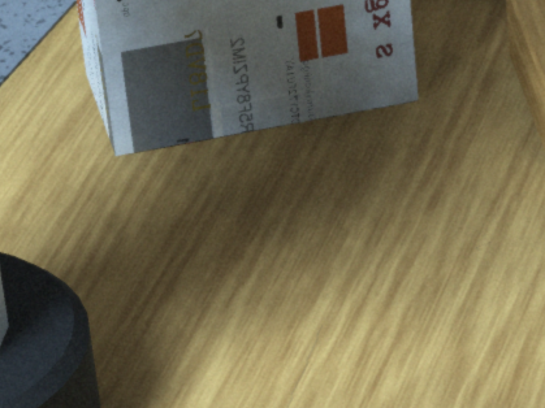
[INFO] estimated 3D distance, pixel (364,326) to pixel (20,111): 193mm
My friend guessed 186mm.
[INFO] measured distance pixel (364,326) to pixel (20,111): 193mm
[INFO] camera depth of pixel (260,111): 1142mm
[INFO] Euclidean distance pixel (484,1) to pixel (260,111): 114mm
